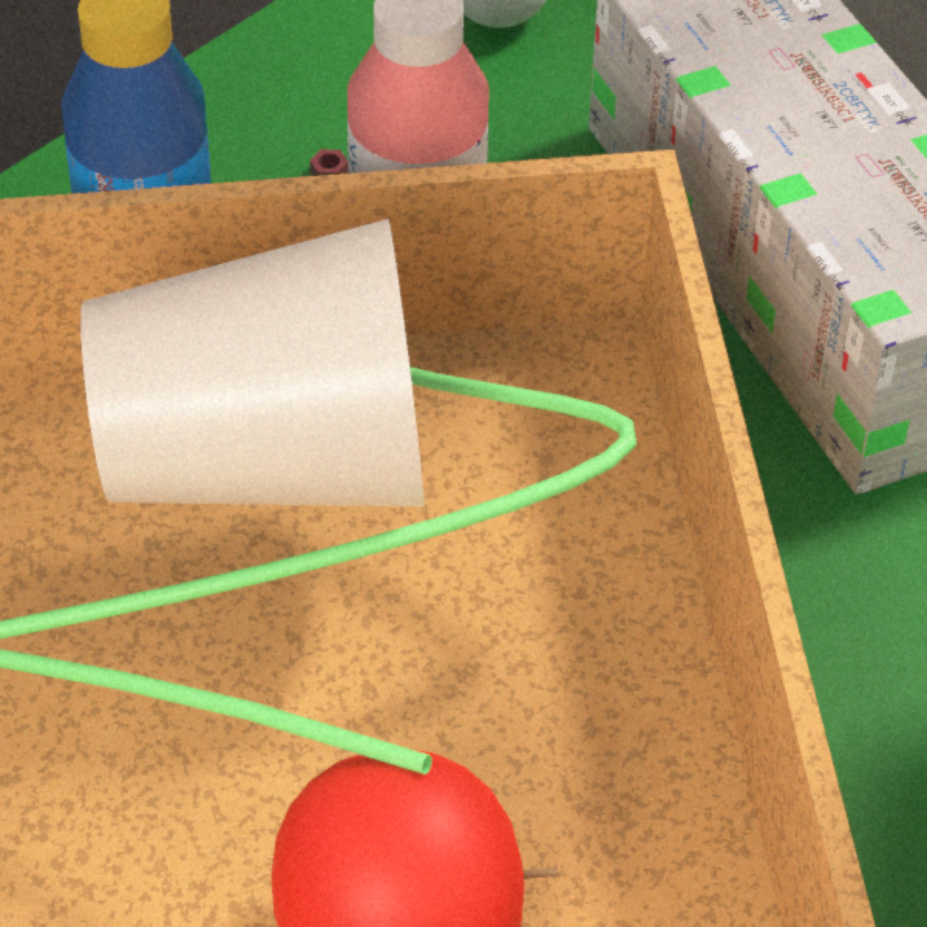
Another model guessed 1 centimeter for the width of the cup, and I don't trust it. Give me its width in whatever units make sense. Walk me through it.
Distance ≈ 78.2 cm
Edge pixels: (87, 402), (409, 362)
Size in the image = √((409 − 87)² + (402 − 362)²) = 324 px
Focal length ≈ 2680 px
True size = distance × size in the image / focal length = 78.2 × 324 / 2680 = 9.5 cm
